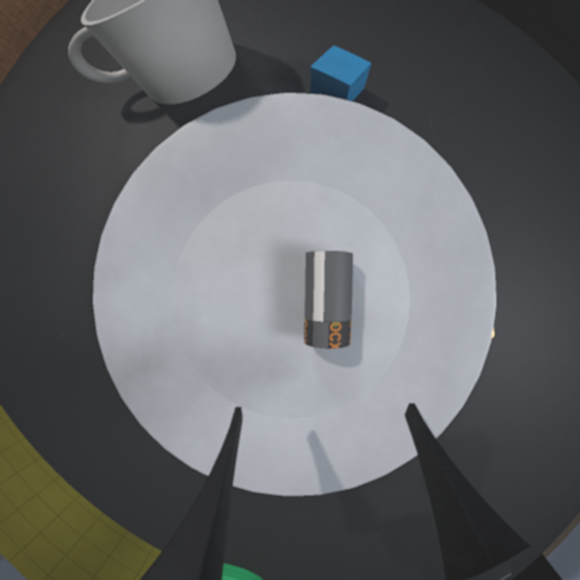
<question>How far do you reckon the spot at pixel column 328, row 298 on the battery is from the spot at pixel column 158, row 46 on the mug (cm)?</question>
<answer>Close to 18.2 cm.</answer>
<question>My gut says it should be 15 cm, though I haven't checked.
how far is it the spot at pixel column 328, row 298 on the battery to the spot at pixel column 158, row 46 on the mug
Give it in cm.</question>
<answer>I'd say 18.2 cm.</answer>
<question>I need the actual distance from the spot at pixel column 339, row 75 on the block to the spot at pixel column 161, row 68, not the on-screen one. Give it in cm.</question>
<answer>11.6 cm</answer>
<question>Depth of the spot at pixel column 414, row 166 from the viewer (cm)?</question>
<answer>Estimated at 14 cm.</answer>
